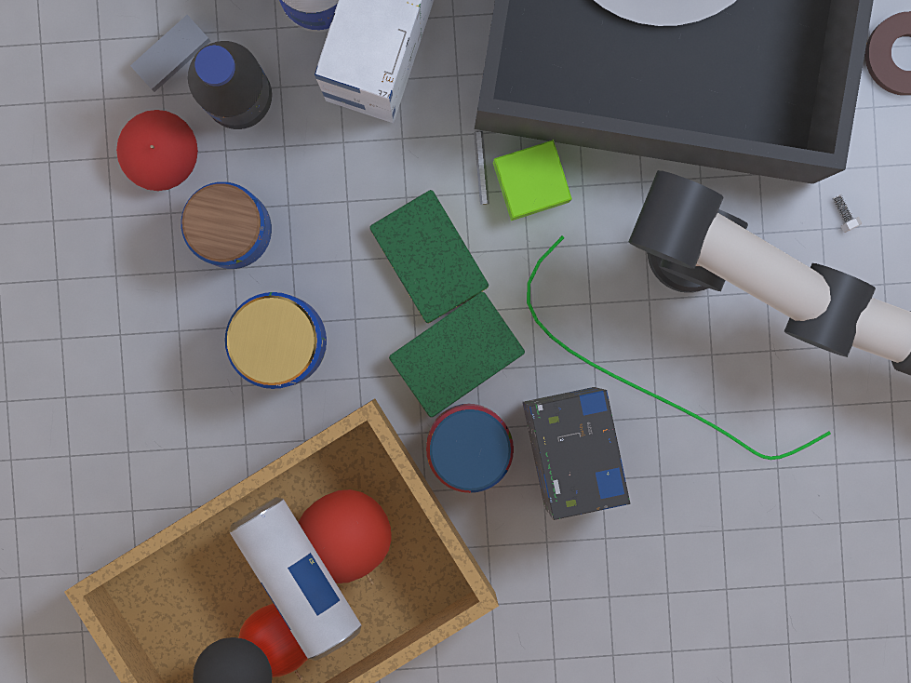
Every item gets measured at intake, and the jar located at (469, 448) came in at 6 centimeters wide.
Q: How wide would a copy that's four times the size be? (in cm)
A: 24 centimeters
